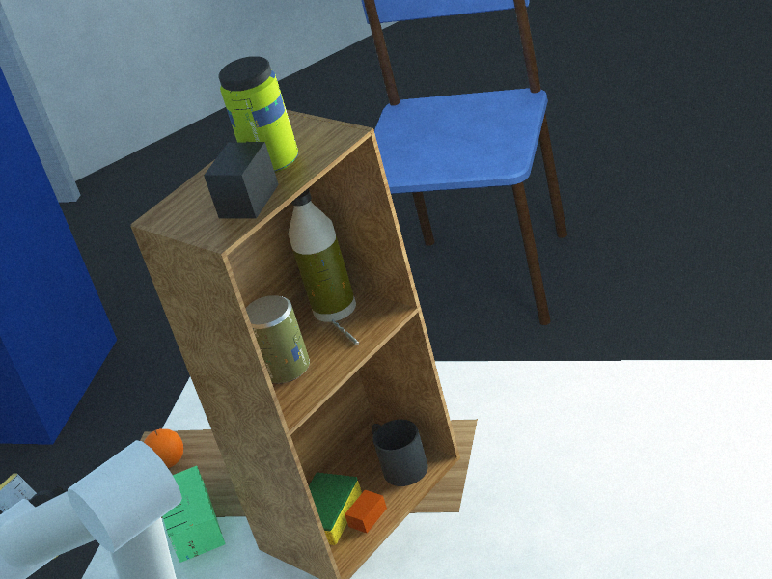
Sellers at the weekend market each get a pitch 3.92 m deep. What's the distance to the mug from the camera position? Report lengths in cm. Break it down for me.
Actual span ≈ 10.7 cm
Edges: (391, 421), (409, 485)
Span in the image = √((409 − 391)² + (485 − 421)²) = 66 px
Focal length ≈ 1420 px
Depth = focal length × actual span ÷ span in the image = 1420 × 10.7 ÷ 66 = 230.2 cm
